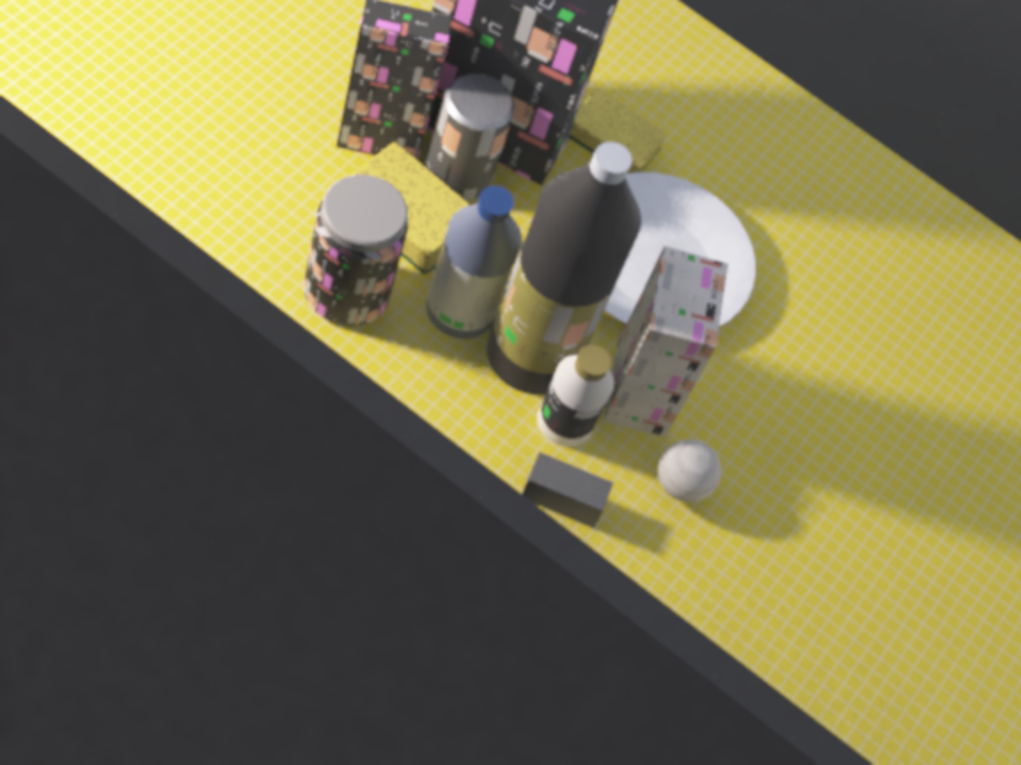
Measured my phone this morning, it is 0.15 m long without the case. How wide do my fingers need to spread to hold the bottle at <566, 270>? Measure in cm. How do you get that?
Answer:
Depth ≈ 158.6 cm
Opposite edges: (521, 249), (613, 285)
Apparent size = √((613 − 521)² + (285 − 249)²) = 99 px
Focal length ≈ 1870 px
Real size = depth × apparent size / focal length = 158.6 × 99 / 1870 = 8.4 cm
